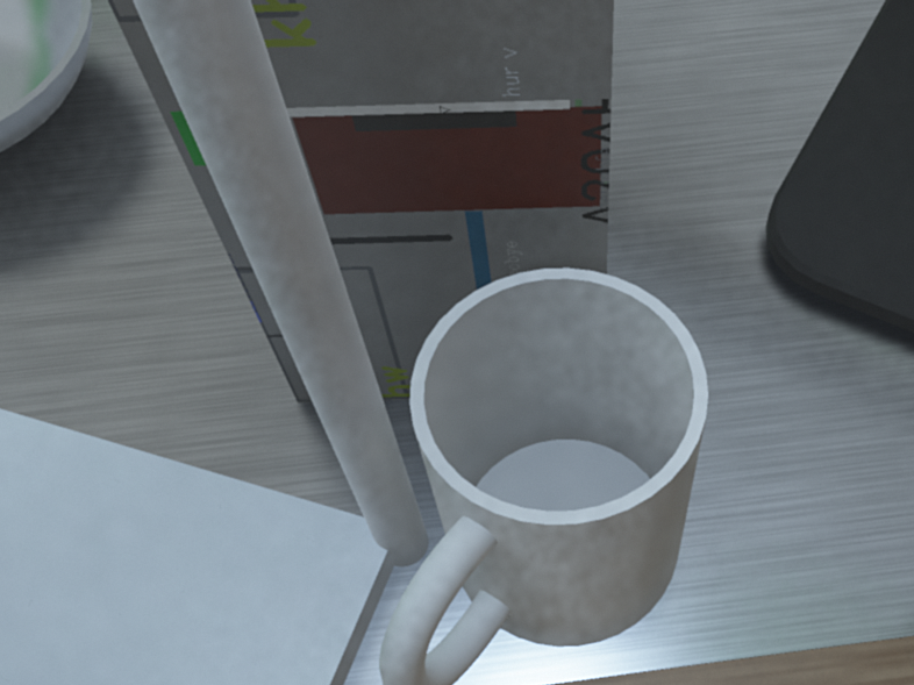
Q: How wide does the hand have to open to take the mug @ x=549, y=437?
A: 6 centimetres
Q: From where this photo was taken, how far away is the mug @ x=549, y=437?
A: 31.7 centimetres
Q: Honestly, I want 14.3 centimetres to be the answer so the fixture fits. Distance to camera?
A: 31.7 centimetres
